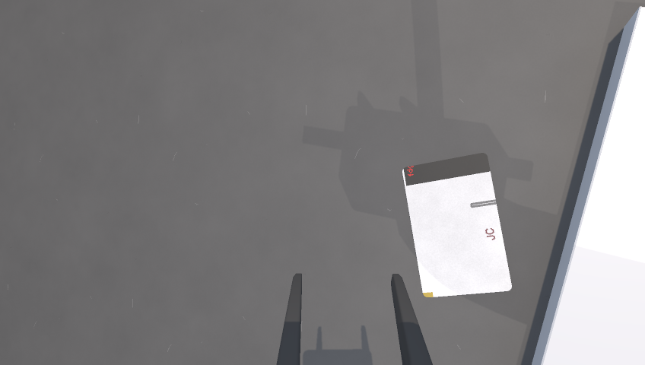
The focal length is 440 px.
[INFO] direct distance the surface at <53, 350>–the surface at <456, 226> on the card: 37.7 cm
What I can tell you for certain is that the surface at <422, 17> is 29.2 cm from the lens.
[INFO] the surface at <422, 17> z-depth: 29.2 cm
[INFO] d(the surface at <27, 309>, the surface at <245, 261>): 24.2 cm
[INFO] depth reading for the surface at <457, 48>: 28.3 cm
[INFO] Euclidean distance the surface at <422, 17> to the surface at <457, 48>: 3.2 cm
